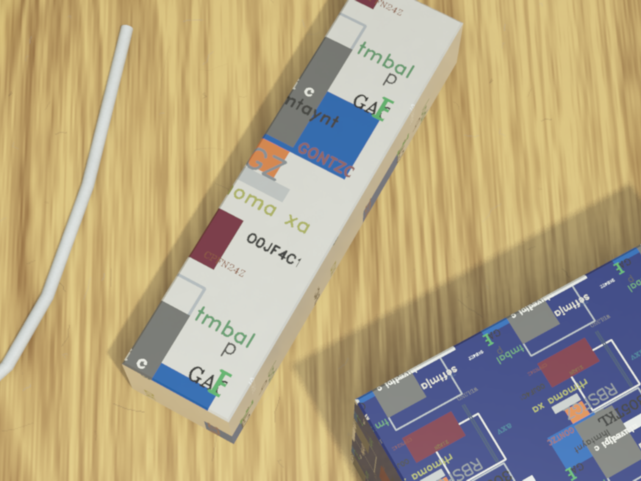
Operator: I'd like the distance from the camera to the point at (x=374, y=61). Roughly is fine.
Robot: 62 cm
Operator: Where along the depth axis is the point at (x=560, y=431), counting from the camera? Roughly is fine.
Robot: 51 cm
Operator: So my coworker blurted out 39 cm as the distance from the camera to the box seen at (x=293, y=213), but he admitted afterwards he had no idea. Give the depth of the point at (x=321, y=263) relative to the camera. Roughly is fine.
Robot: 59 cm
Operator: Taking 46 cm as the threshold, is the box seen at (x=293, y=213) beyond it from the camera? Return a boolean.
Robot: true
